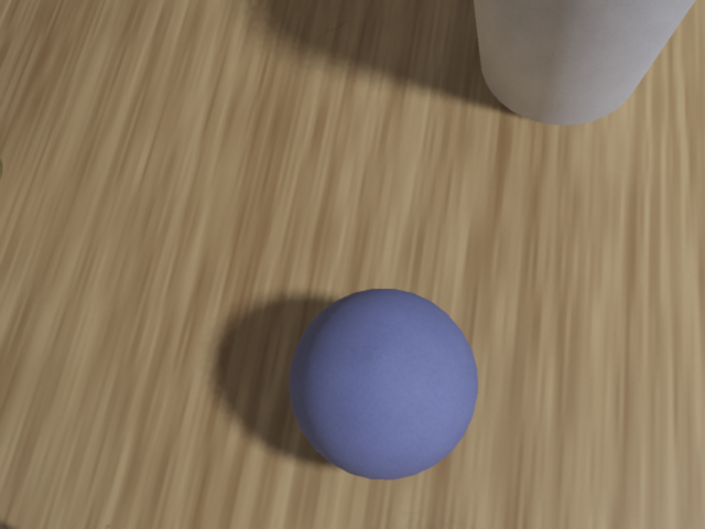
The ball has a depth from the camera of 202 millimeters.
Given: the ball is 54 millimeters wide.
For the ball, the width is 54 millimeters.
